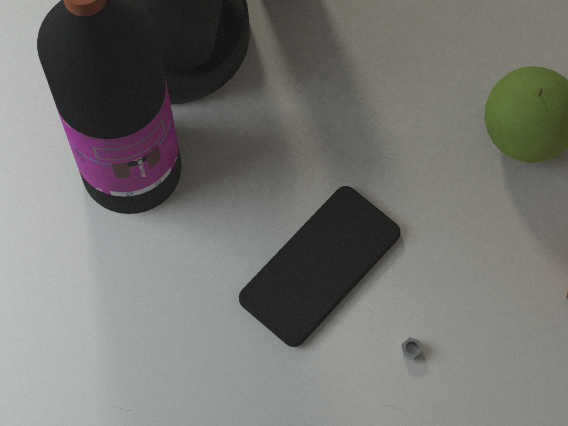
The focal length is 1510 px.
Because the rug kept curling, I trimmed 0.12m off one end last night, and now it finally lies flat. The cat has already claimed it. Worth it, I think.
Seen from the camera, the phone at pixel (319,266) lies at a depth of 1.3m.
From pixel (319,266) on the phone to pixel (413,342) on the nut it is 0.1m.
